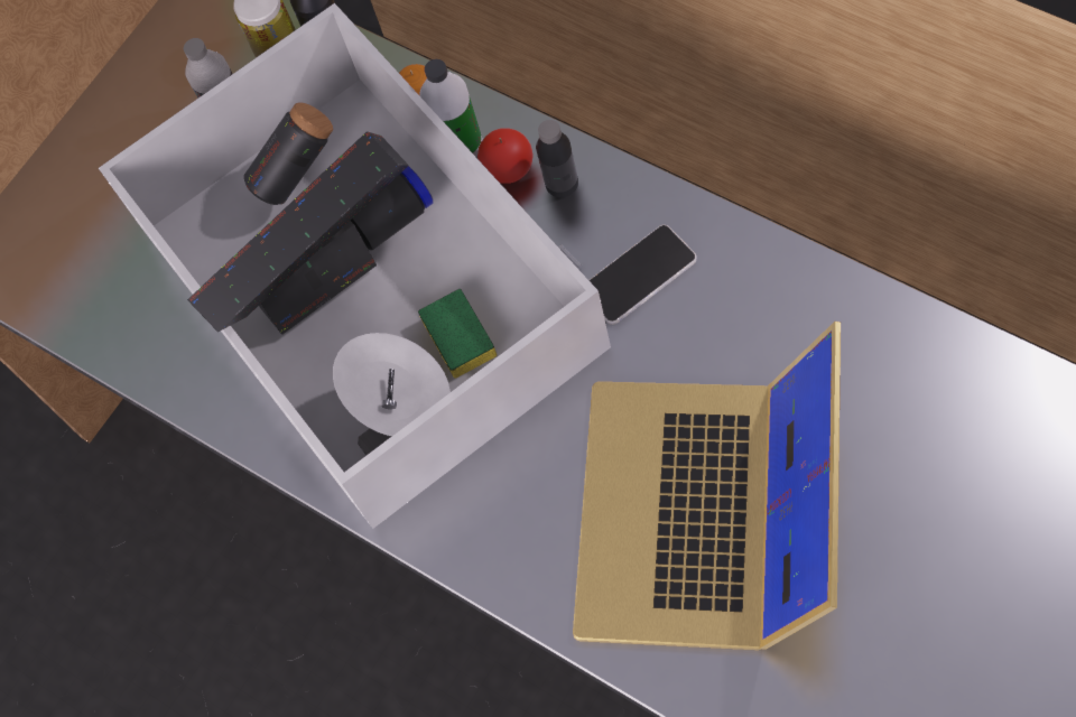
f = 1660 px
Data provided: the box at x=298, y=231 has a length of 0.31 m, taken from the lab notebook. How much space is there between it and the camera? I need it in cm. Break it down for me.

True span = 31.0 cm (given)
Endpoints: (205, 318), (390, 146)
Span in pixels = √((390 - 205)² + (318 - 146)²) = 253 px
Depth = focal length · true span / span in pixels = 1660 · 31.0 / 253 = 203.4 cm
